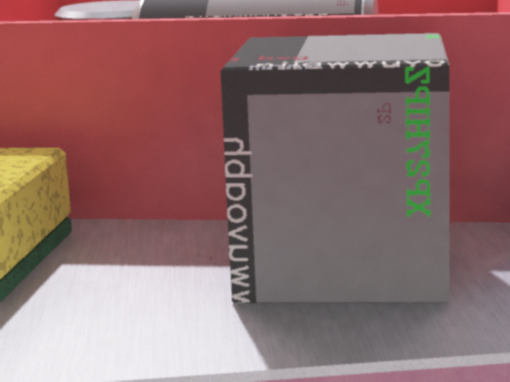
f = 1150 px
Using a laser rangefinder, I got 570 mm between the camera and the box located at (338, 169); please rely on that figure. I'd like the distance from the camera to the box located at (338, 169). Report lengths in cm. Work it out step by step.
Distance from the camera ≈ 57.0 cm (from the question)
No estimate is needed, so the answer is 57.0 cm.
